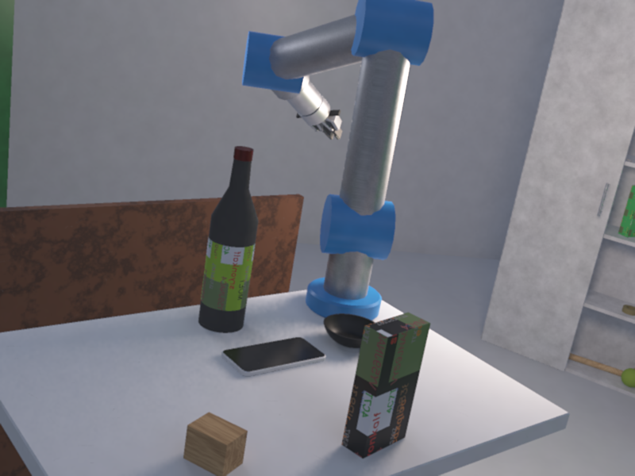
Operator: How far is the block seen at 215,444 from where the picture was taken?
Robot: Somewhere near 92.1 cm.
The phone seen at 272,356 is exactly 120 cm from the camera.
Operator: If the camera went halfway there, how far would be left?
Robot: That comes to 60 cm.
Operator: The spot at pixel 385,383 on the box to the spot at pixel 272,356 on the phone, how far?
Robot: It comes to 27.4 cm.
